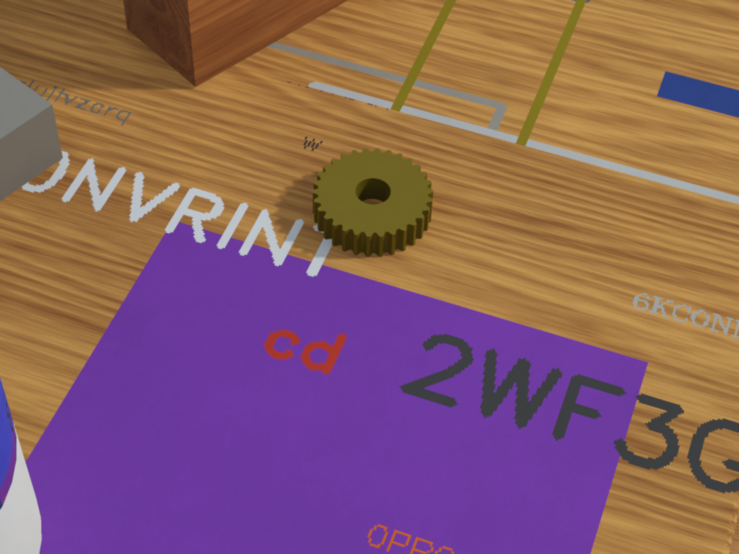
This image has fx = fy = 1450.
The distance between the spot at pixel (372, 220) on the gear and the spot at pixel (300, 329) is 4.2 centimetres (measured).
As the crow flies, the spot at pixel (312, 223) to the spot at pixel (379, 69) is 7.5 centimetres.
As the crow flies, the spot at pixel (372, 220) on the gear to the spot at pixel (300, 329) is 4.2 centimetres.
